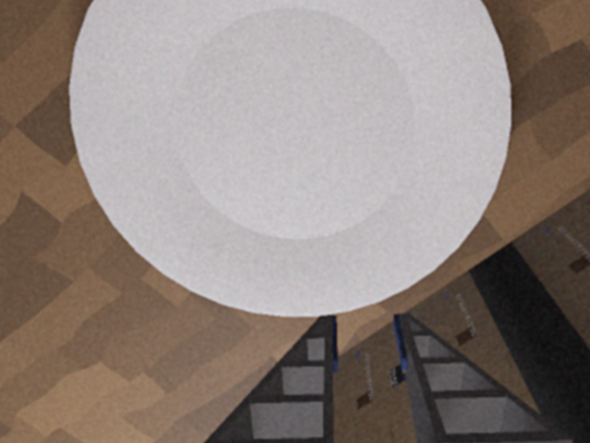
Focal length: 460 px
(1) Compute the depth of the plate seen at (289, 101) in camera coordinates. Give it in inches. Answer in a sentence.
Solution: The distance from the camera to the plate seen at (289, 101) is 11.3 inches.
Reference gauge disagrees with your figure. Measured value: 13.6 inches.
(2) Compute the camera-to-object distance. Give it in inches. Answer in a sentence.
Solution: The plate seen at (289, 101) has a depth from the camera of 13.6 inches.
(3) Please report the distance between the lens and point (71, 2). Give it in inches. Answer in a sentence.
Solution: The camera sees point (71, 2) at a depth of 12.9 inches.
